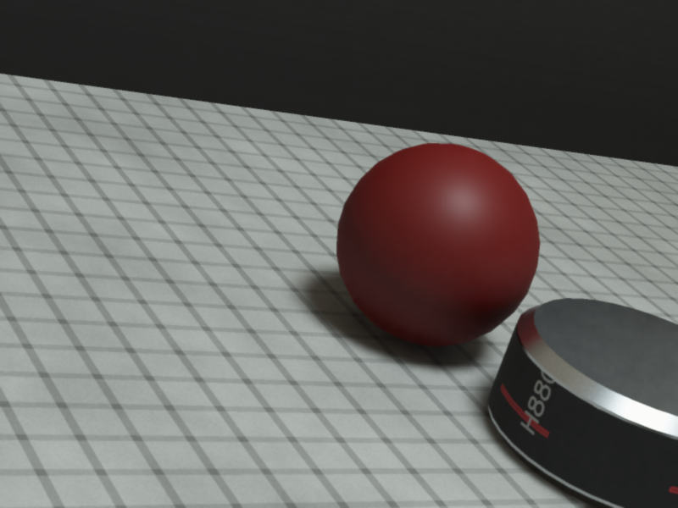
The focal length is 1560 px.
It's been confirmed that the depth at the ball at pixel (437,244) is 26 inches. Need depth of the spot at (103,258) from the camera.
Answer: roughly 27.4 inches
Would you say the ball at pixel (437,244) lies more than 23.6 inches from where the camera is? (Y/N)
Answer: Y
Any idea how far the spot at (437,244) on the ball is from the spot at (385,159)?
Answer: roughly 2.3 inches
